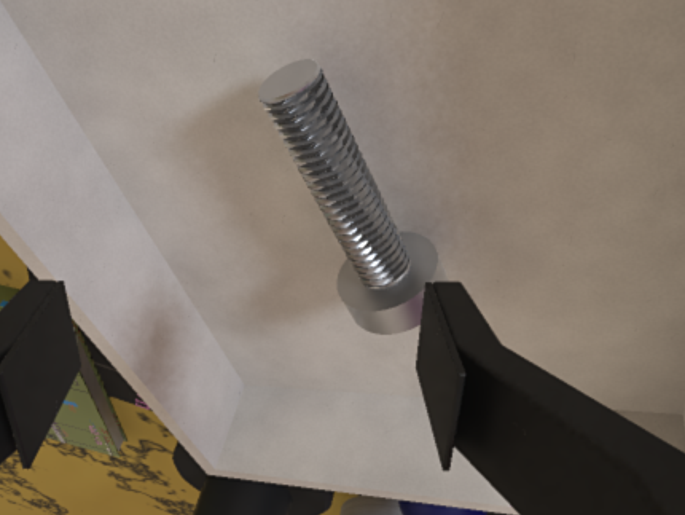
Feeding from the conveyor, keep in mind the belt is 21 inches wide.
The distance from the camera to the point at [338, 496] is 14.2 inches.
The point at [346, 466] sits 9.4 inches from the camera.
